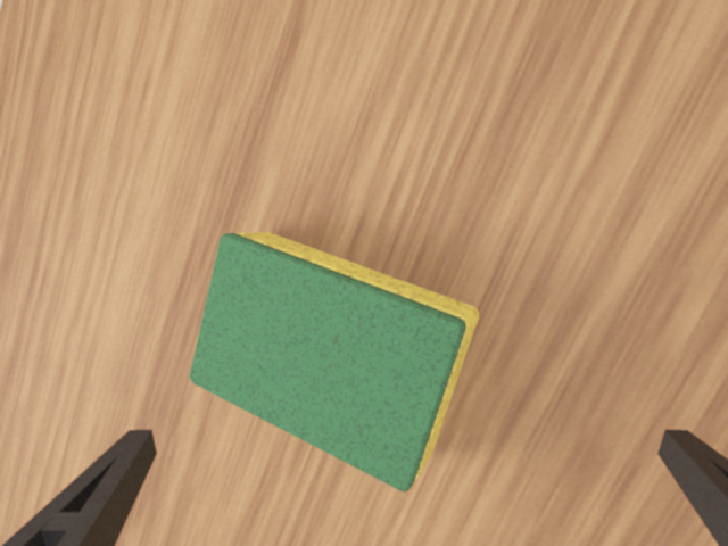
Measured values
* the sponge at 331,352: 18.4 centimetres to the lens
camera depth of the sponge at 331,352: 18.4 centimetres
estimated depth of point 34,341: 29.7 centimetres
